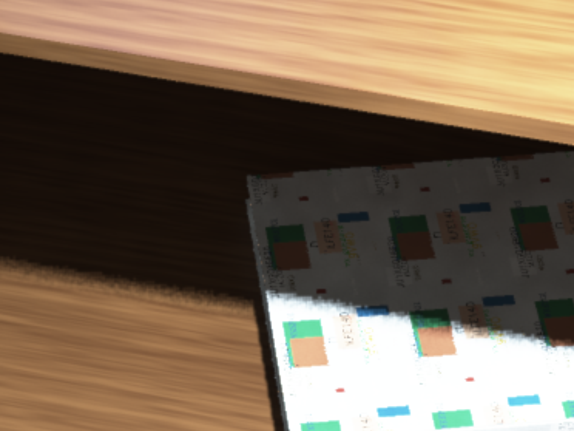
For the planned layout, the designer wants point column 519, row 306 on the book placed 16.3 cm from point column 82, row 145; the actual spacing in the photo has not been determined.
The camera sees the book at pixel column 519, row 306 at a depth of 107.3 cm.
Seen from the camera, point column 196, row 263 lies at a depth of 110.6 cm.
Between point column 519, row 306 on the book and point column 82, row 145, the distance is 22.4 cm.
